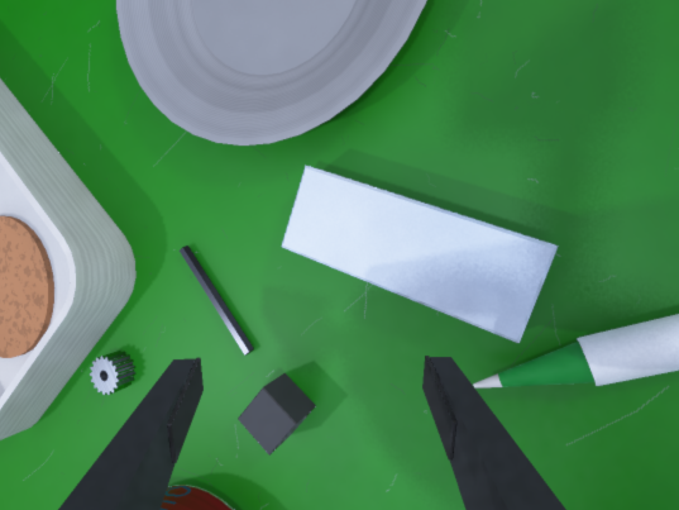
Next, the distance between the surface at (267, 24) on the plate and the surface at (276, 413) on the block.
My estimate is 171 mm.
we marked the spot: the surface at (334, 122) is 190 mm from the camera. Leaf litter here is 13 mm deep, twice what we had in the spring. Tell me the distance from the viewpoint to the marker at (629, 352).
The depth is 144 mm.
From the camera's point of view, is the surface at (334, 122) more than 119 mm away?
yes
